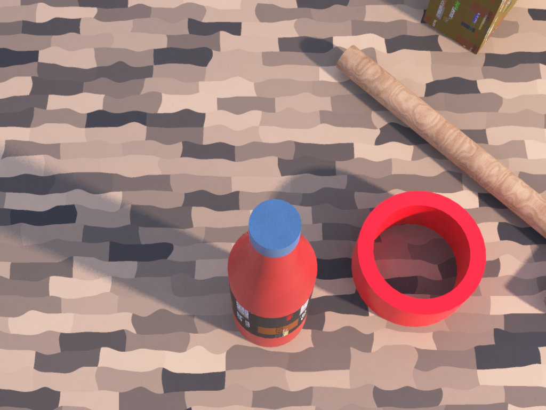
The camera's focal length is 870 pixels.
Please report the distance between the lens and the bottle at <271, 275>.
~21.3 inches

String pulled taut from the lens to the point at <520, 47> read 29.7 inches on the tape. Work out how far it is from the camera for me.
29.7 inches

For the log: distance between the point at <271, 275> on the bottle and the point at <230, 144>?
~9.1 inches

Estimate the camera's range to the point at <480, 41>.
~28.8 inches

